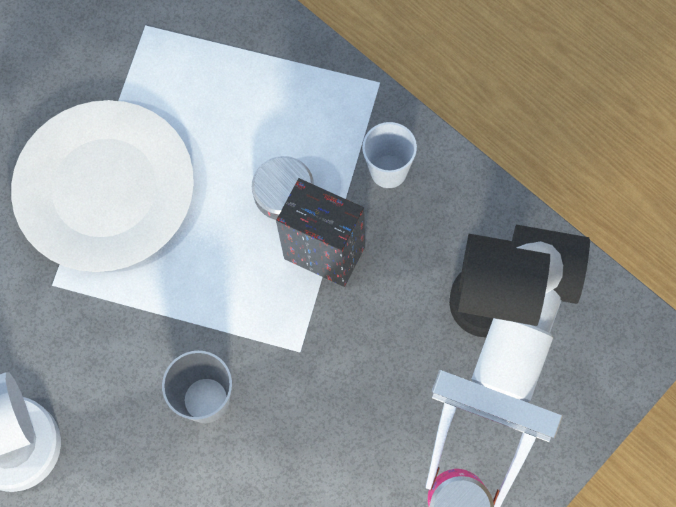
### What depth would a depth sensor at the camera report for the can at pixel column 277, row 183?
181 cm

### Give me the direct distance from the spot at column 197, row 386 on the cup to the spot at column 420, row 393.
29 cm

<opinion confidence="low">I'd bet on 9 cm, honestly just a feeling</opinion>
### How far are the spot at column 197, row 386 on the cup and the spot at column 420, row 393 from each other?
29 cm

